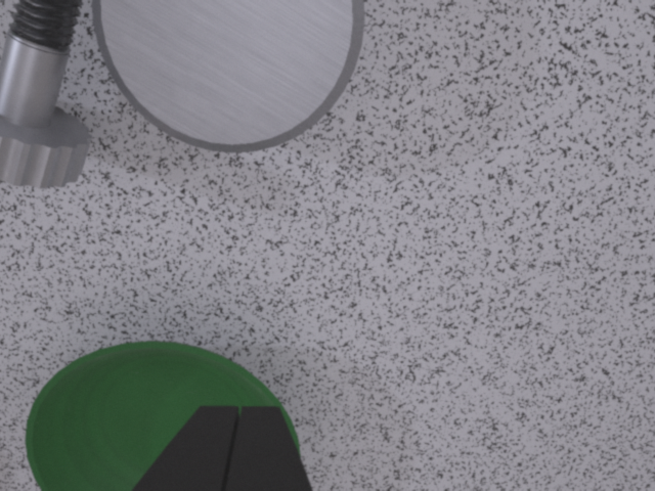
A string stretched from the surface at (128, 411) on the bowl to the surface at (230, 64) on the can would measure 17.3 centimetres.
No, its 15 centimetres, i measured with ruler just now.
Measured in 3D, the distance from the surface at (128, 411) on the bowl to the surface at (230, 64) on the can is 15 centimetres.
